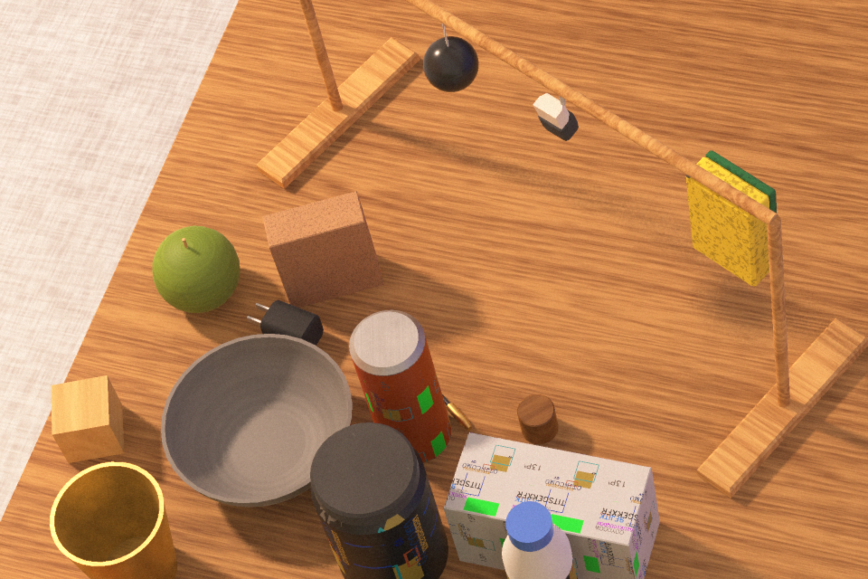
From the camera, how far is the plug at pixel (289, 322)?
approximately 1.78 m
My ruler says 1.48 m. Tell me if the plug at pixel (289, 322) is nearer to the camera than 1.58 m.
yep
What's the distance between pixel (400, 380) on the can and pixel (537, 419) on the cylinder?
approximately 0.1 m
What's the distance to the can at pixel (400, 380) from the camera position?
approximately 1.35 m
